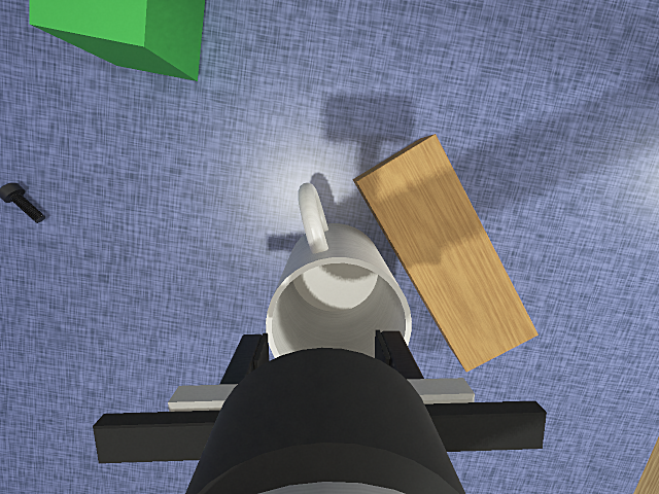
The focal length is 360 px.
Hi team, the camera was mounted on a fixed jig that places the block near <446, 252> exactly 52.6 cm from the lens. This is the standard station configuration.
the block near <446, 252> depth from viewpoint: 52.6 cm.
